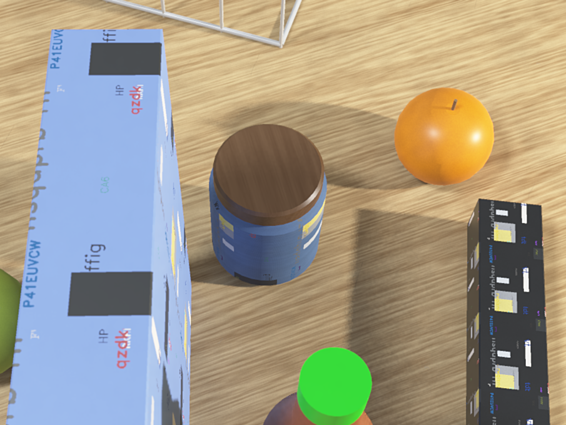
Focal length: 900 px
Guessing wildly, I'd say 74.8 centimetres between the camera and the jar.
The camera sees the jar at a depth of 56.5 centimetres.
